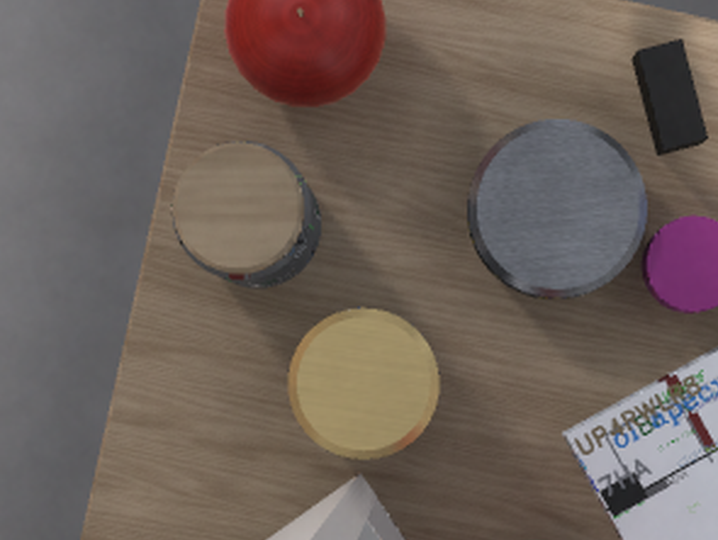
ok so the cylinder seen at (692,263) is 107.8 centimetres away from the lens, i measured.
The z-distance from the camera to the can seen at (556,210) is 107.1 centimetres.
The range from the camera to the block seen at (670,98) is 107.6 centimetres.
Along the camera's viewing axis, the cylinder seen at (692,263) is 107.8 centimetres out.
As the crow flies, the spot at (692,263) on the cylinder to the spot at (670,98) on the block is 7.9 centimetres.
